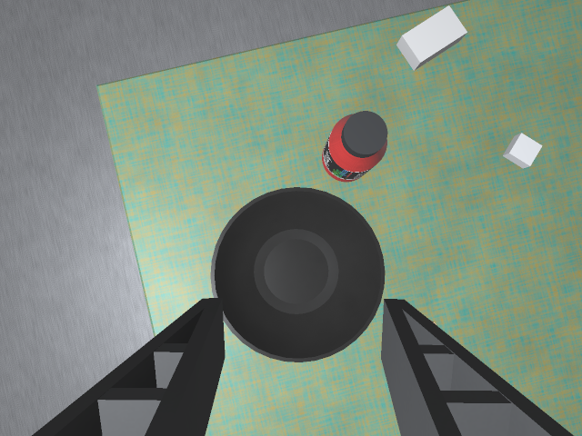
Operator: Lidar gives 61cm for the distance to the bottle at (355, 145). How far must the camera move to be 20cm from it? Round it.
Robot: 41cm
